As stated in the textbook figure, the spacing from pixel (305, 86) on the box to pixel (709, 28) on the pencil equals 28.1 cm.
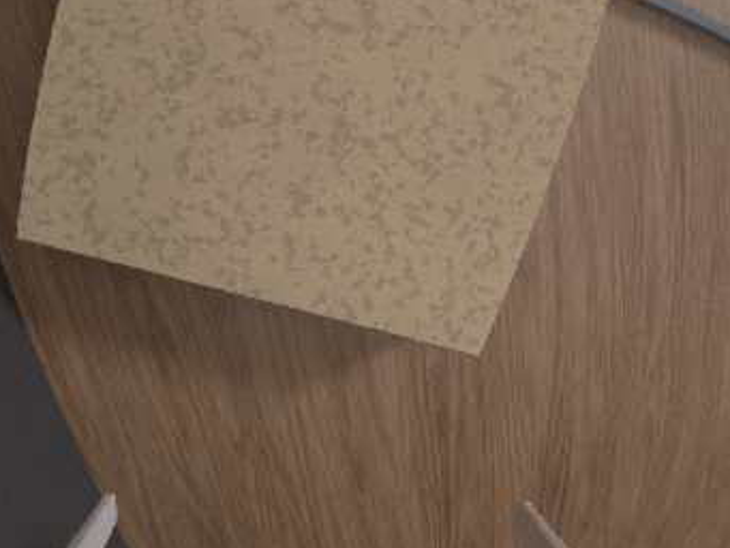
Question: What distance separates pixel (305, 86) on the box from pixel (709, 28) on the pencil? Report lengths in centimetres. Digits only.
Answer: 28.1

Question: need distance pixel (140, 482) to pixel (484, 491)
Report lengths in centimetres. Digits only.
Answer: 27

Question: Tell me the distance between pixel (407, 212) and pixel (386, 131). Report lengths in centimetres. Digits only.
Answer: 4.3

